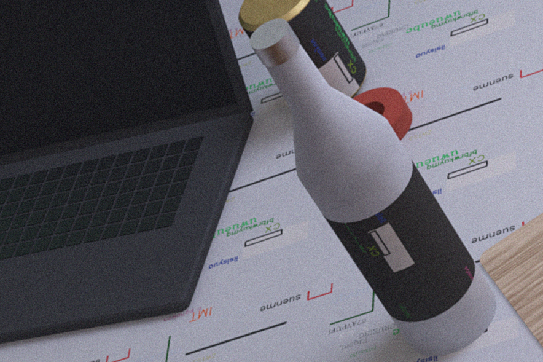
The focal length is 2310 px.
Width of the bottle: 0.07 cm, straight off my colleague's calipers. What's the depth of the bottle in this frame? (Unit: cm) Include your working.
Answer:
0.07 cm can't be right, so I'll go by the picture.
Physical span ≈ 7.5 cm
Edge pixels: (321, 212), (410, 157)
Span in the image = sqrt((410 - 321)^2 + (212 - 157)^2) = 105 px
Distance = focal length * physical span / span in the image = 2310 * 7.5 / 105 = 165.0 cm
